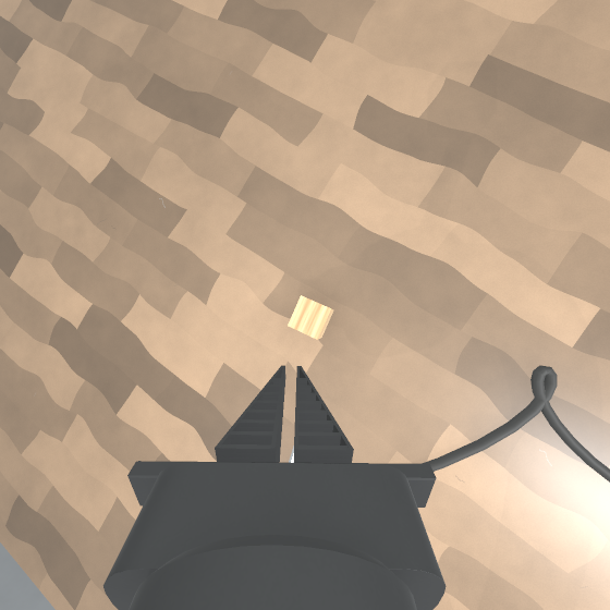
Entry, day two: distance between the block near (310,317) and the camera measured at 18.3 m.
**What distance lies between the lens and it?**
18.3 m can't be right. It looks like about 18.3 centimeters.

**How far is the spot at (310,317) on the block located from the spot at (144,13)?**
around 35.4 centimeters

